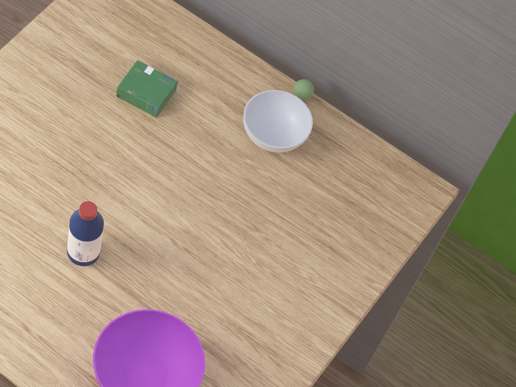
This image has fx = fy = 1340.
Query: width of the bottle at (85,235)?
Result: 0.06m
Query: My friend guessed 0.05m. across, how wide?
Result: 0.06m
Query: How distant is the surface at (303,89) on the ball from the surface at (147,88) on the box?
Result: 0.3m
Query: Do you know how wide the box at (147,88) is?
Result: 0.09m
